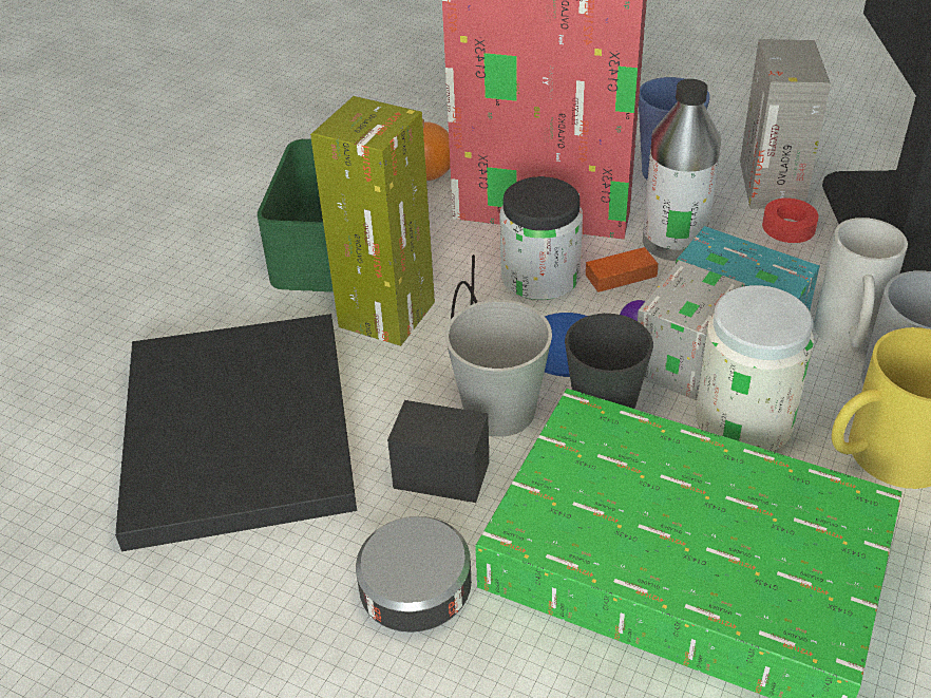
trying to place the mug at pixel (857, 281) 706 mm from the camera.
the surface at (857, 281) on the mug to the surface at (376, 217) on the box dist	437 mm
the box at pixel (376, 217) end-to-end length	230 mm
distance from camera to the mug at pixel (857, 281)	976 mm
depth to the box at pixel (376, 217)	933 mm
